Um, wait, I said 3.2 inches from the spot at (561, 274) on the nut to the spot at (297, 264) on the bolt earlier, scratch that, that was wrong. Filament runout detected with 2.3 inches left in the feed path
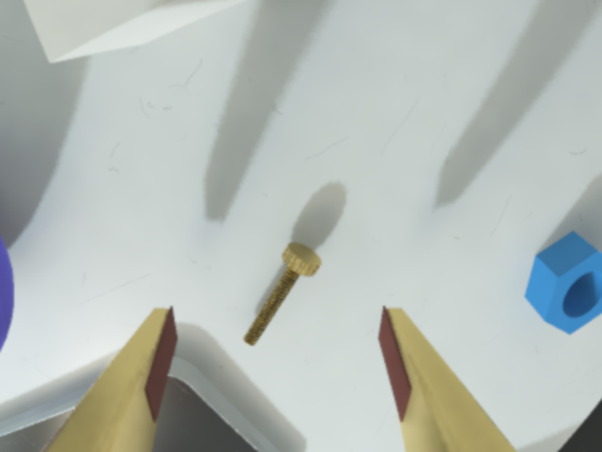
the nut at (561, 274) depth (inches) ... 4.3
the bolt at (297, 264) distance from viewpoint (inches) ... 4.2
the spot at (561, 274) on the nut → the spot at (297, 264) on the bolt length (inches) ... 2.9
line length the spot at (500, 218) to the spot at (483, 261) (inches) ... 0.5
